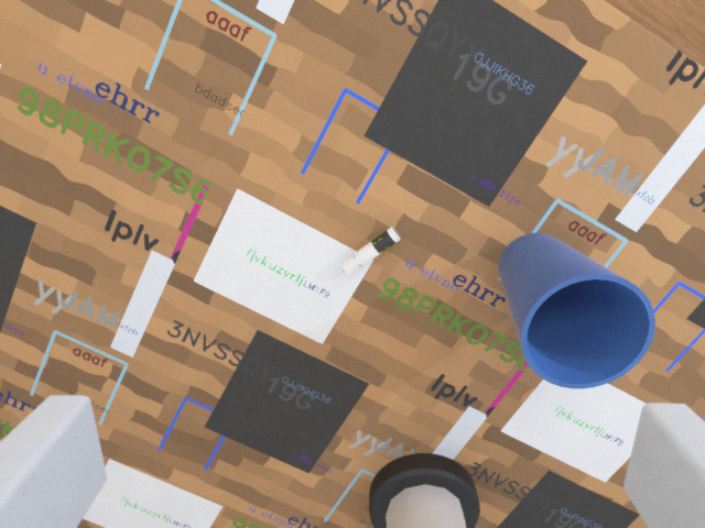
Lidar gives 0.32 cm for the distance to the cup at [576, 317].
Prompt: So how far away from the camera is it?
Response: Roughly 0.32 m. The 0.32 cm figure must have the wrong number or unit.

